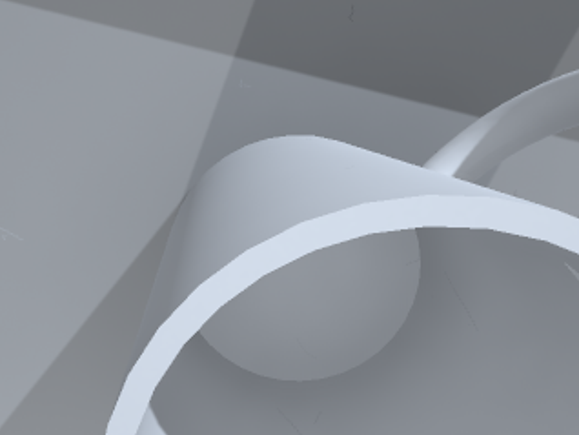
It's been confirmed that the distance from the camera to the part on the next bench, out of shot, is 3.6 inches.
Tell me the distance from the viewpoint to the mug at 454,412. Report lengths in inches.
5.2 inches

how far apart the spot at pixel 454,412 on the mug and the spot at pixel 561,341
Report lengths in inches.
1.4 inches

